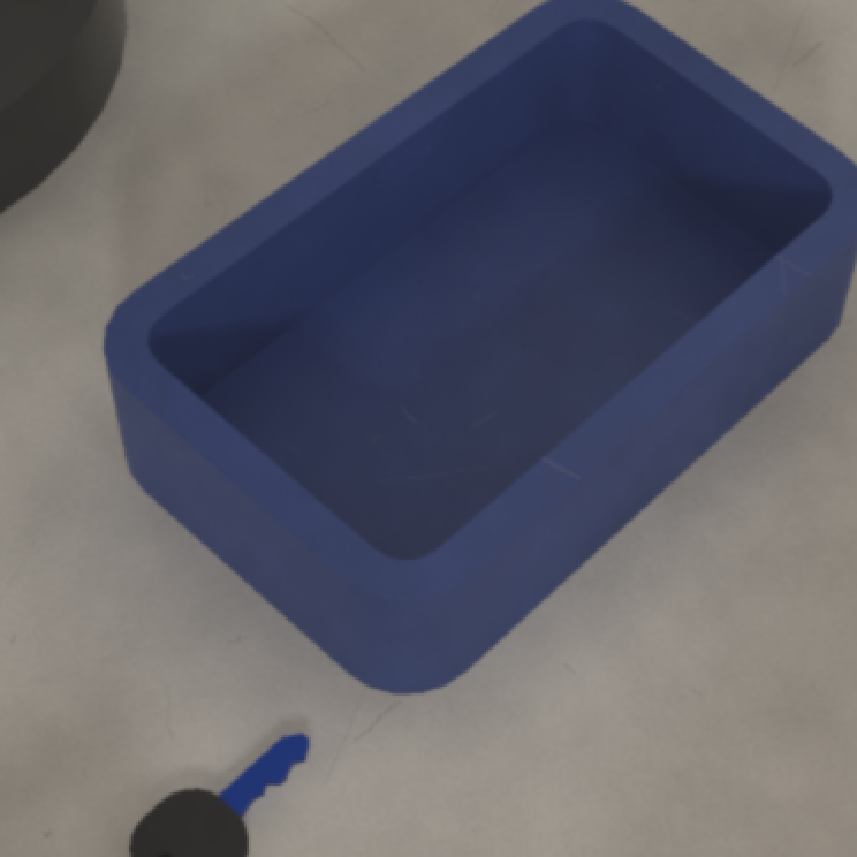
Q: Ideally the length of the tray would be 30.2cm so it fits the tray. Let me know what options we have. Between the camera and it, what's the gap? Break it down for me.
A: Physical span: about 14.3 cm
Edges: (217, 556), (739, 78)
Span in the image = sqrt((739 - 217)^2 + (556 - 78)^2) = 708 px
Focal length: about 2120 px
Distance from the camera = focal length * physical span / span in the image = 2120 * 14.3 / 708 = 42.8 cm
